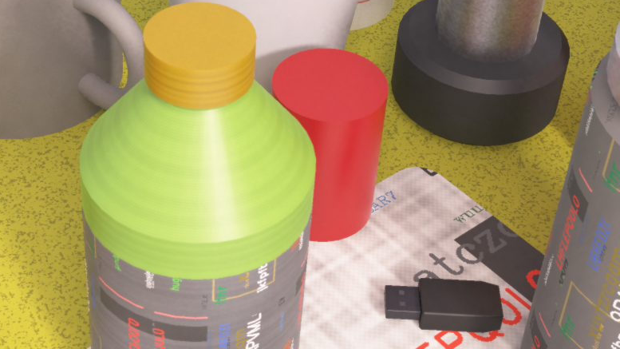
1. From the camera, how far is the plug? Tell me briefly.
I'd estimate 445 mm.
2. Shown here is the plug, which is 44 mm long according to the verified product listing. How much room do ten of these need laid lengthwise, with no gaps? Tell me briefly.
That would be 440 mm.
